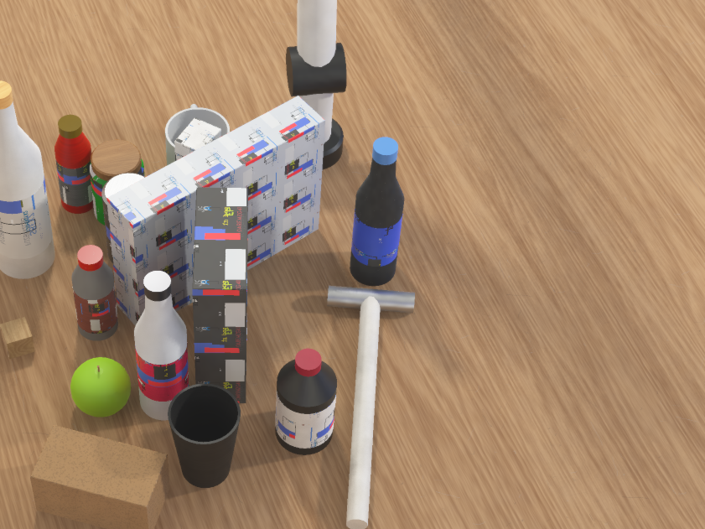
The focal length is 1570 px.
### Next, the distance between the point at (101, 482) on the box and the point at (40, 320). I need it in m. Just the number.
0.31

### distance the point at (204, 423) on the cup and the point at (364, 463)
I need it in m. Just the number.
0.19

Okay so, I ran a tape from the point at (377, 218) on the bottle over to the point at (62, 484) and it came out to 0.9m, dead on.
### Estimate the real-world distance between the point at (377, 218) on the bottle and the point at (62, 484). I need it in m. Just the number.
0.9

